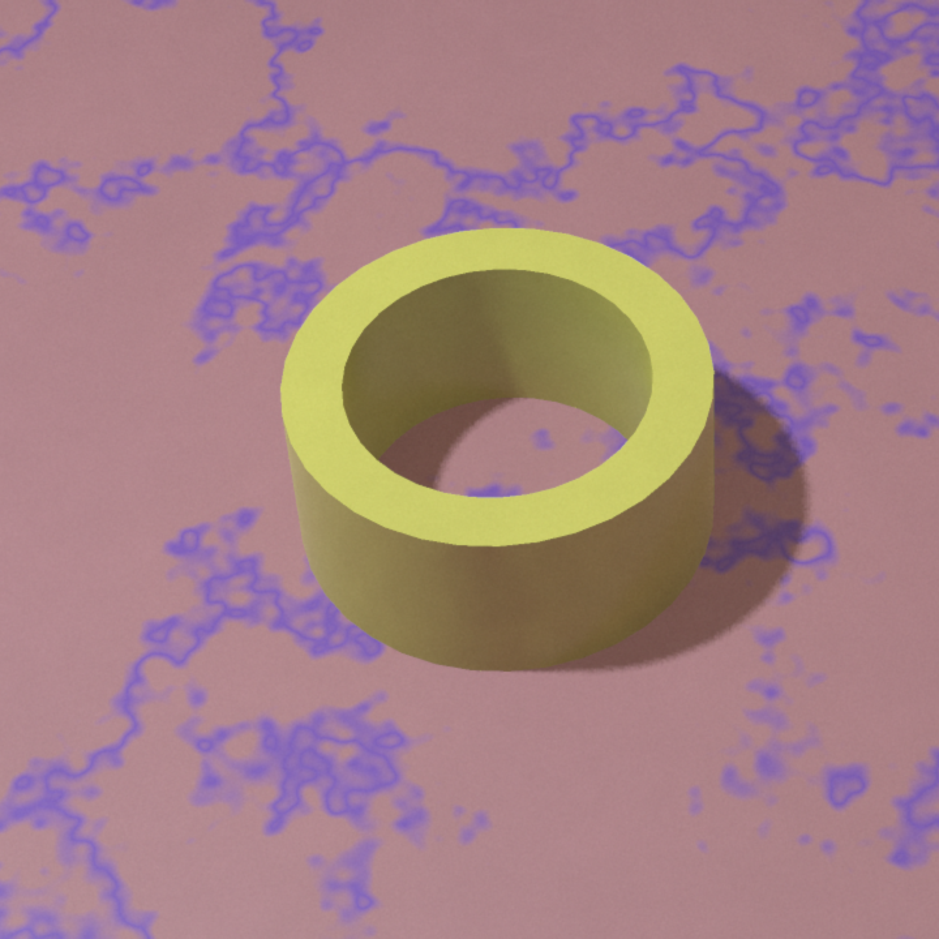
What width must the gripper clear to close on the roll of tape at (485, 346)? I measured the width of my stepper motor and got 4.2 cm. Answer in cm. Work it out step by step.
Distance ~ 72.6 cm
Opposite edges: (288, 449), (712, 449)
Span in pixels = 712 - 288 = 424 px
Focal length ~ 3020 px
Real span = distance * span in pixels / focal length = 72.6 * 424 / 3020 = 10.2 cm
